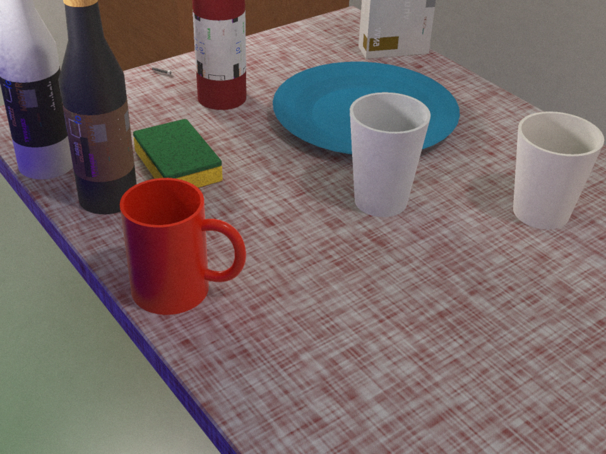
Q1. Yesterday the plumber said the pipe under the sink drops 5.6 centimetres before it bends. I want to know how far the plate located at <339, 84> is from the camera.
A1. 106.8 centimetres

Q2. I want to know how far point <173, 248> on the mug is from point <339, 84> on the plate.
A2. 44.4 centimetres

